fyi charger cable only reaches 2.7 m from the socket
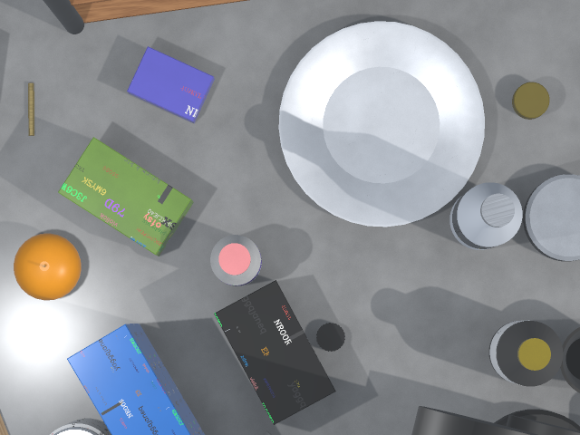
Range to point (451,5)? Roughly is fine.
2.6 m
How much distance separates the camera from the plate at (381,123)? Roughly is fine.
2.6 m
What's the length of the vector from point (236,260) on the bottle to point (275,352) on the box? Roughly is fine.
0.1 m
